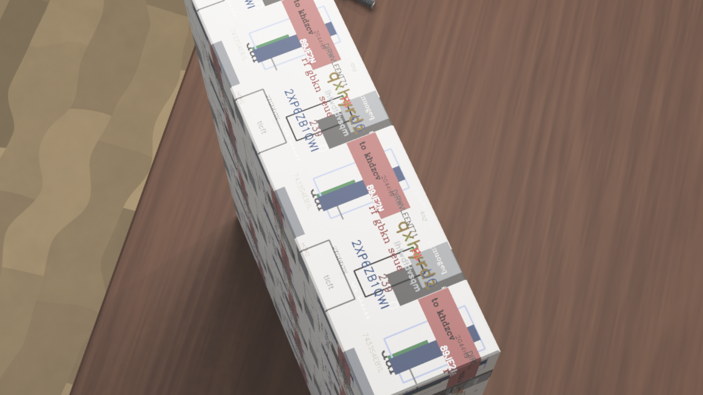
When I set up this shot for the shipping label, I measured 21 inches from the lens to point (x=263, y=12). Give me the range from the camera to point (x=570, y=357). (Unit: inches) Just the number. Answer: 31.7
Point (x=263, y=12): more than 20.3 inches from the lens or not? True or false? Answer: True.
